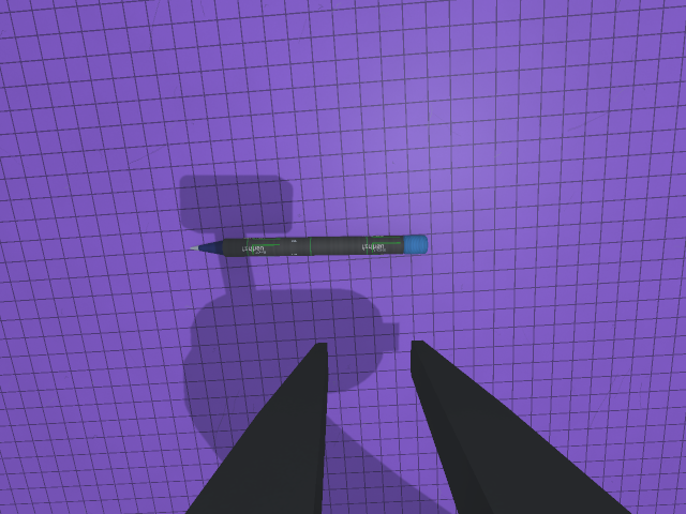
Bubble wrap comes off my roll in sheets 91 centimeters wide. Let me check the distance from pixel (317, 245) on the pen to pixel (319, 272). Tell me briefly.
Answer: It's about 2 centimeters.
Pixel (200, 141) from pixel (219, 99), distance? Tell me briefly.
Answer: roughly 2.4 centimeters
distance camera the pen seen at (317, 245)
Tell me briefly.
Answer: 20.4 centimeters from the camera.
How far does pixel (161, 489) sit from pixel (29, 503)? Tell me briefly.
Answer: Around 8.8 centimeters.
